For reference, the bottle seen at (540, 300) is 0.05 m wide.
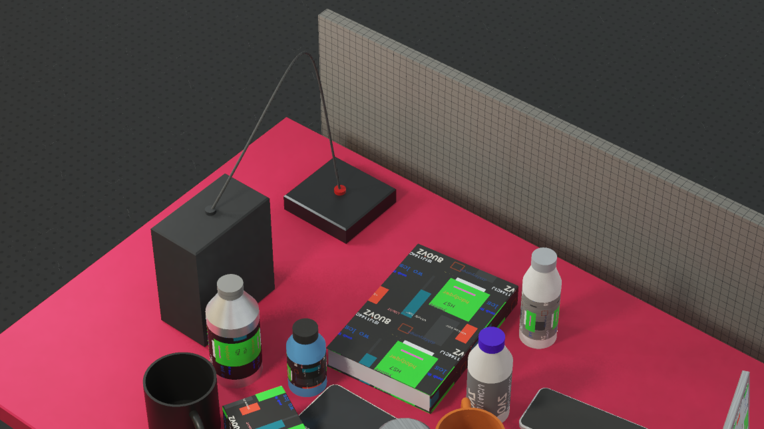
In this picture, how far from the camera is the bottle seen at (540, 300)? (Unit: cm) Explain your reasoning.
Actual span ≈ 5.0 cm, as given
Endpoints: (522, 296), (559, 299)
Span in pixels = √((559 − 522)² + (299 − 296)²) = 37 px
Focal length ≈ 1750 px
Depth = focal length × actual span ÷ span in pixels = 1750 × 5.0 ÷ 37 = 236.5 cm
